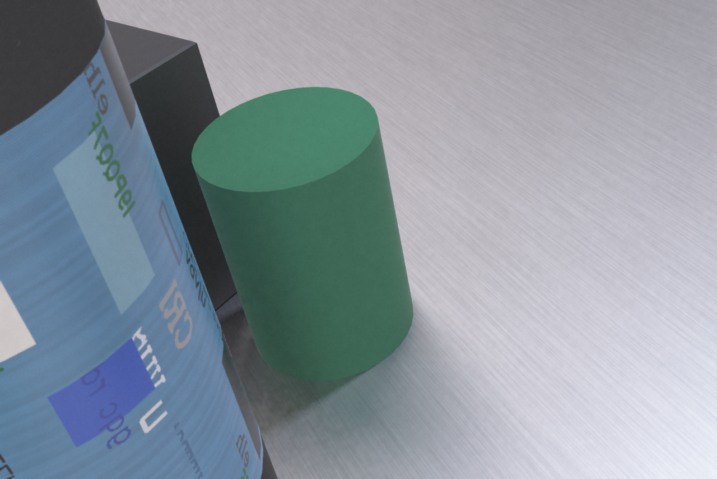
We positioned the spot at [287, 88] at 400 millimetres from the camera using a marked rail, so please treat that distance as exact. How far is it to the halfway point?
Going by the figure you gave, it's 200 millimetres.
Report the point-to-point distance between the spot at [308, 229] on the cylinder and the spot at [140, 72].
Straight-line distance, the spot at [308, 229] on the cylinder to the spot at [140, 72]: 66 millimetres.
